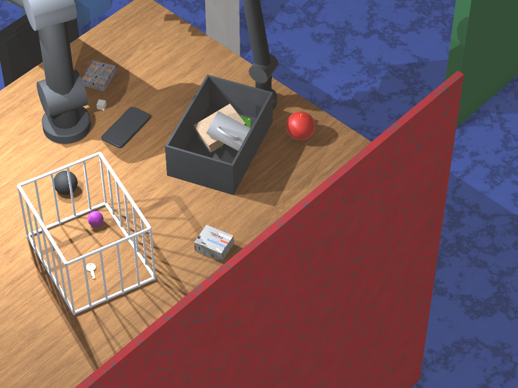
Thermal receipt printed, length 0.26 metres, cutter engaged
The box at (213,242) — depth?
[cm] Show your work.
Actual size: about 9.1 cm
Edges: (198, 236), (230, 249)
Apparent size = sqrt((230 - 198)^2 + (249 - 236)^2) = 35 px
Focal length: about 1490 px
Distance = focal length * actual size / apparent size = 1490 * 9.1 / 35 = 387.4 cm
